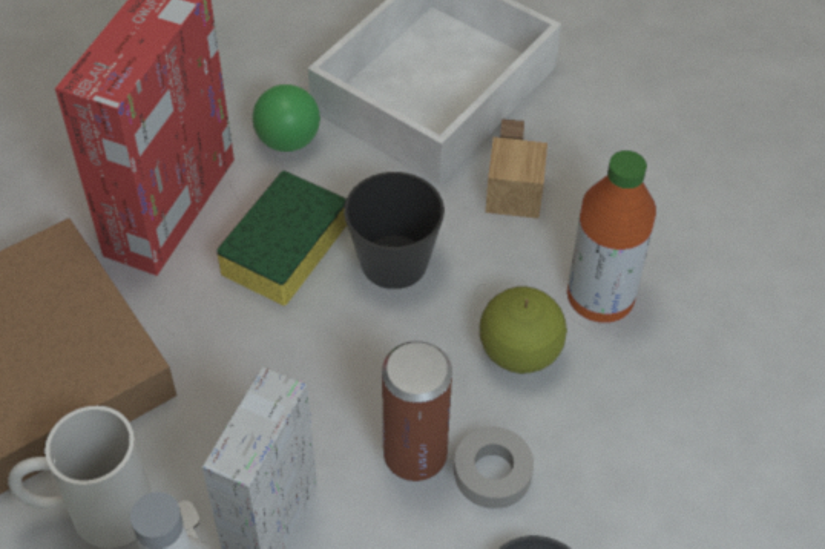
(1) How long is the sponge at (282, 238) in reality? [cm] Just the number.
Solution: 11.5
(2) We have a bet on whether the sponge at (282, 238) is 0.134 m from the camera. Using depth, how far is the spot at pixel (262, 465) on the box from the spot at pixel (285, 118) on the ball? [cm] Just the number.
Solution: 42.9
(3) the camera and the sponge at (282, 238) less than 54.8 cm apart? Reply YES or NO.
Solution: NO
